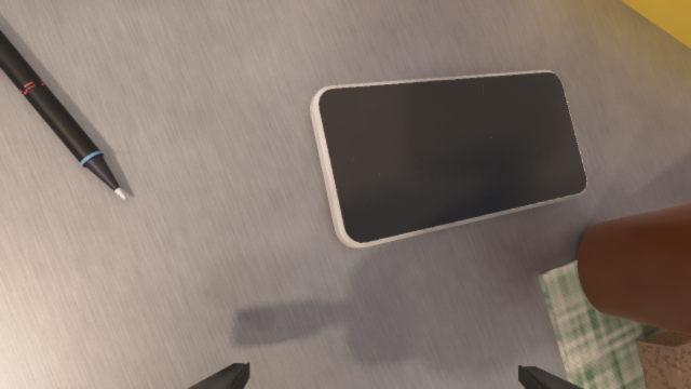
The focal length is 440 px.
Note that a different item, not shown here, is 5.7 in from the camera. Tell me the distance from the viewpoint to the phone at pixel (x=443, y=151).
about 8.5 in
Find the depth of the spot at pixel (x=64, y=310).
about 6.1 in
